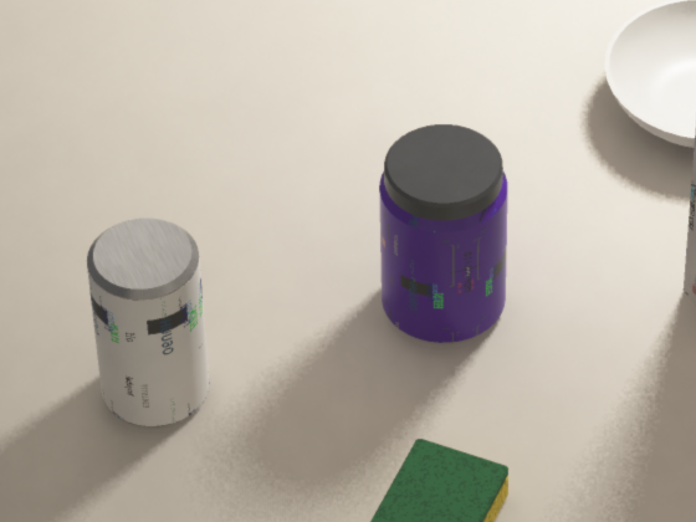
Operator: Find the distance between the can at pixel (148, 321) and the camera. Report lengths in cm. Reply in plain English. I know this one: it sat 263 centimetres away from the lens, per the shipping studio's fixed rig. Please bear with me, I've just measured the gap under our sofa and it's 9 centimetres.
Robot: The depth is 263 centimetres.
